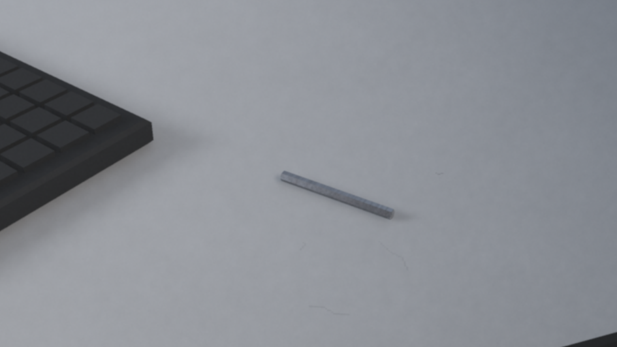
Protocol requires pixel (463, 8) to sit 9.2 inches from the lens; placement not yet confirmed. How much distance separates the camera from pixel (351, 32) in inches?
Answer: About 18.7 inches
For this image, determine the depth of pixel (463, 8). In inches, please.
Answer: About 20.1 inches
